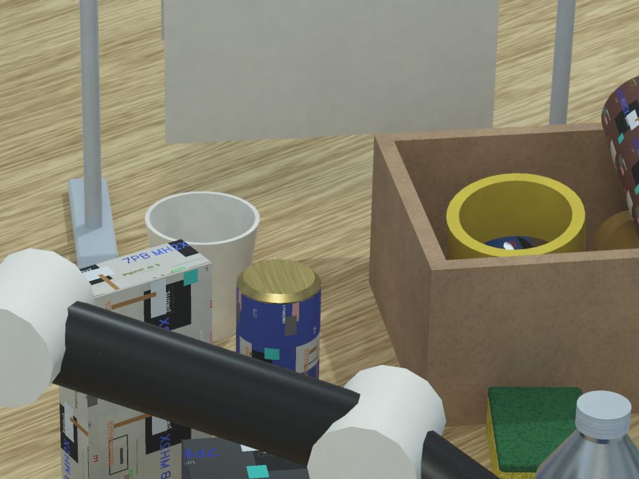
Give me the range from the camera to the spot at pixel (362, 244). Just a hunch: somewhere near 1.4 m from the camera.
1.9 m.
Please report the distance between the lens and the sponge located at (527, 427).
1.62 m.
